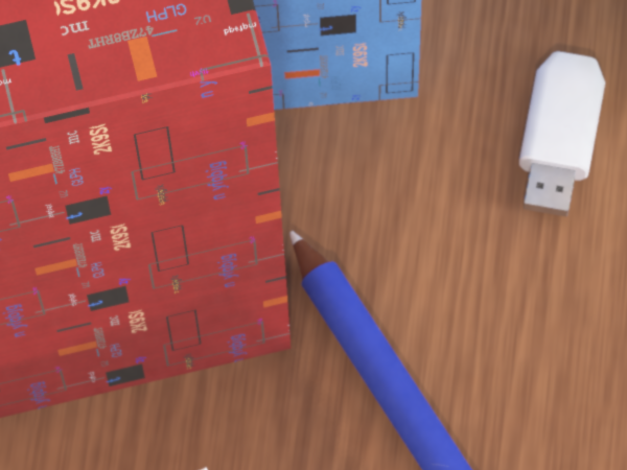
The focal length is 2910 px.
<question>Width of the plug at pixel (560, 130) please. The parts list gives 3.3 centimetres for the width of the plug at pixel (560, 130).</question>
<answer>3.3 centimetres</answer>
